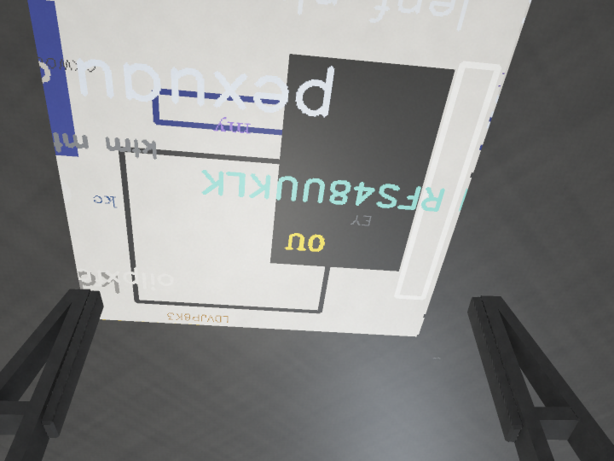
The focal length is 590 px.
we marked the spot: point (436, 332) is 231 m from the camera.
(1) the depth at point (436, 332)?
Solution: That 231 m doesn't fit this picture. I'd estimate 231 millimetres.
